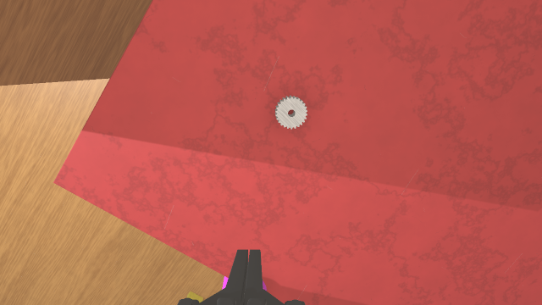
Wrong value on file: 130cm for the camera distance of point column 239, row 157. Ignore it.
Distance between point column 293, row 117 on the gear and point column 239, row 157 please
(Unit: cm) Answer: around 11.4 cm
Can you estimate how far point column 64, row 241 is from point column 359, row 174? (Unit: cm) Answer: around 165.1 cm
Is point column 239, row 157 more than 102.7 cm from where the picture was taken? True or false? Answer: false
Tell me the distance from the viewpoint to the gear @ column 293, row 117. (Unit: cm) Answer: around 39.2 cm
